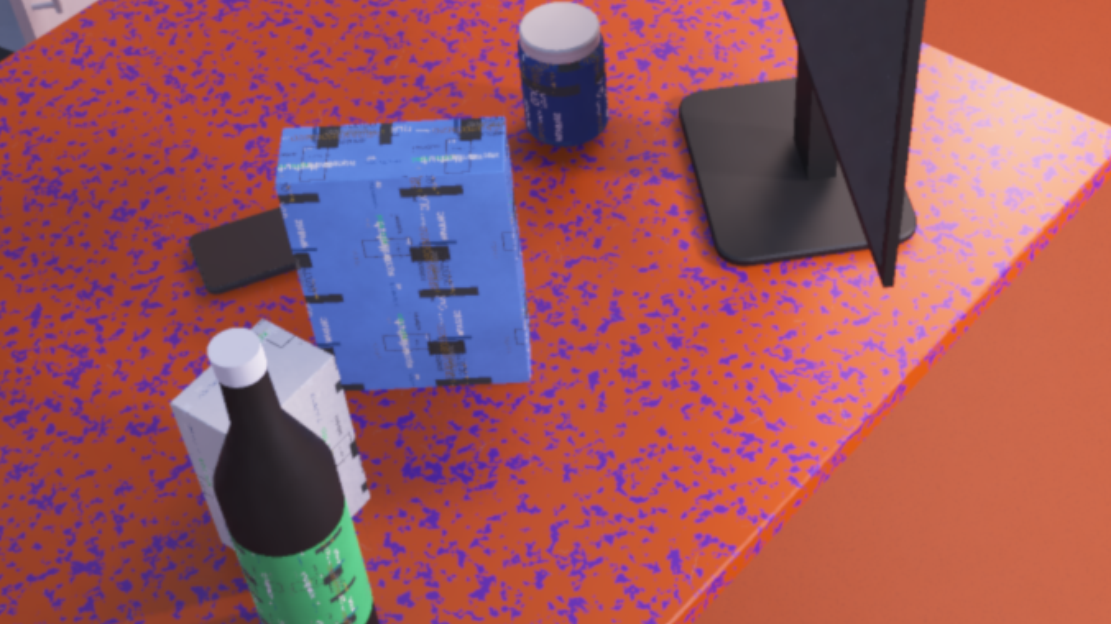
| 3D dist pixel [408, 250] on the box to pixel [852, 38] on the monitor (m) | 0.34 |
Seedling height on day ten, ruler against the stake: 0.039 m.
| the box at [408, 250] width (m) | 0.16 |
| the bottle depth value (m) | 1.06 |
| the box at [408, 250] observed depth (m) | 1.24 |
